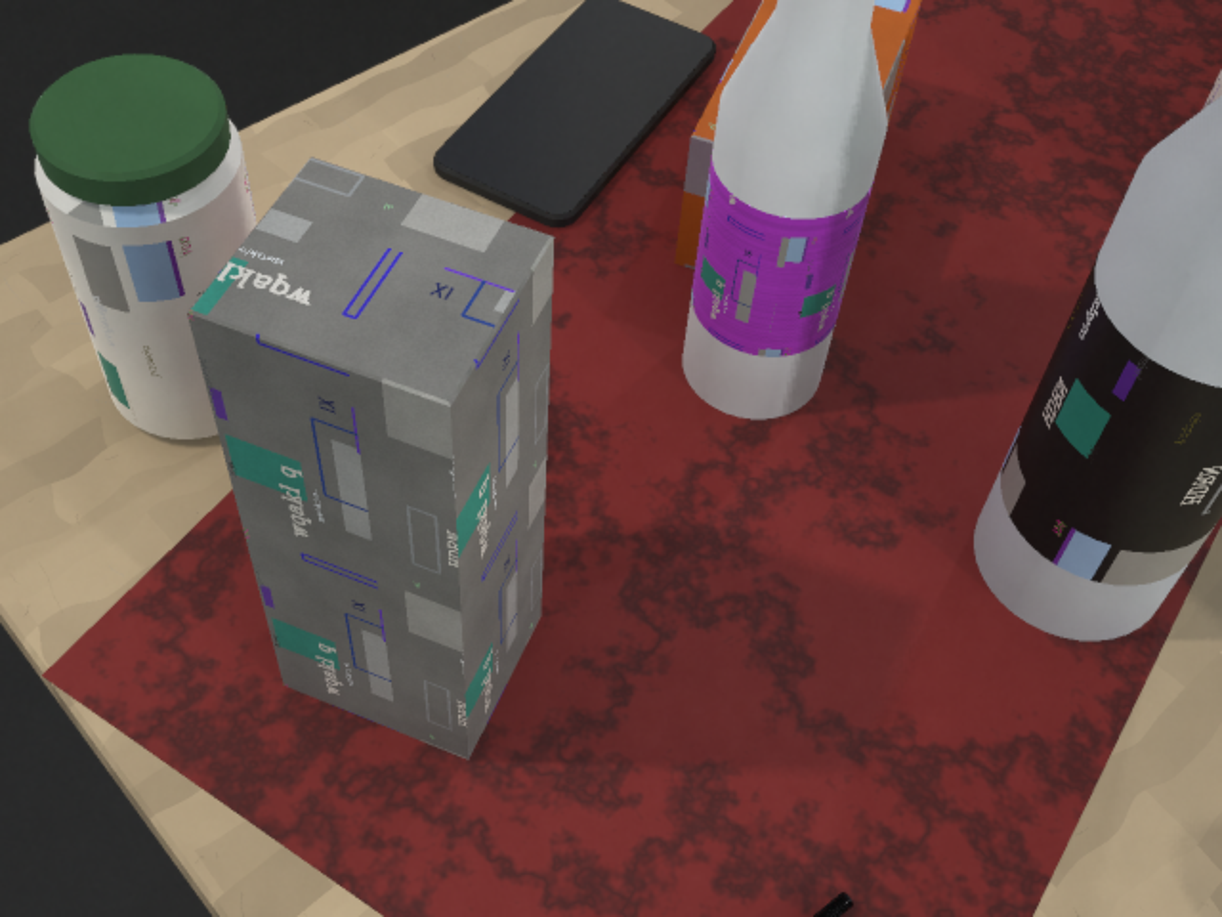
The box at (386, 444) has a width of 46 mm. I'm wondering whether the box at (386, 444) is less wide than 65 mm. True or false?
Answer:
true
